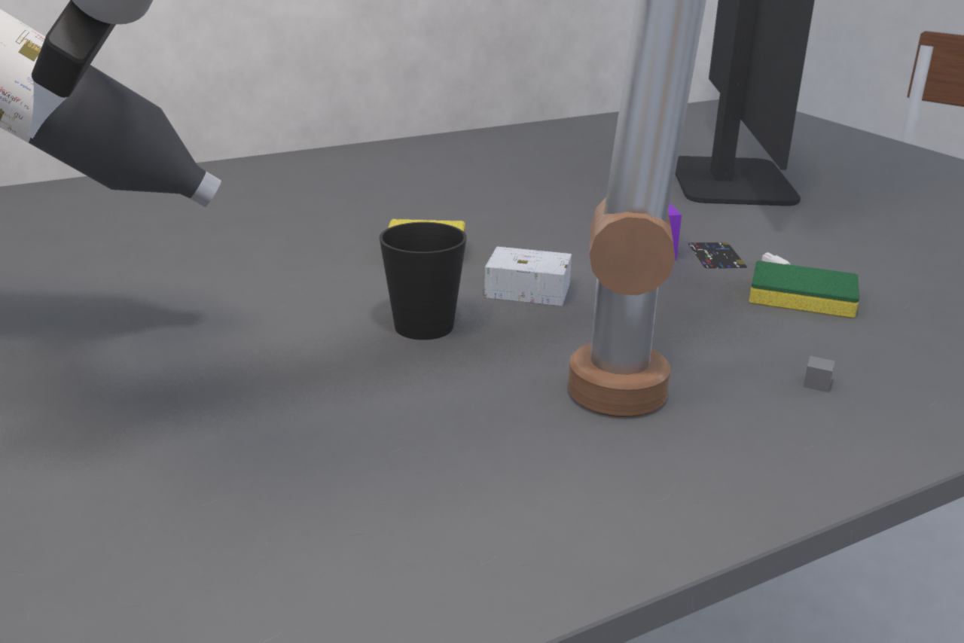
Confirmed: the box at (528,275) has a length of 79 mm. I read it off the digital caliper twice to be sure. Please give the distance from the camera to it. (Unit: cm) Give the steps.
Real size ≈ 7.9 cm (given)
Endpoints: (485, 271), (569, 280)
Apparent size = √((569 − 485)² + (280 − 271)²) = 84 px
Focal length ≈ 930 px
Distance = focal length × real size / apparent size = 930 × 7.9 / 84 = 87.5 cm
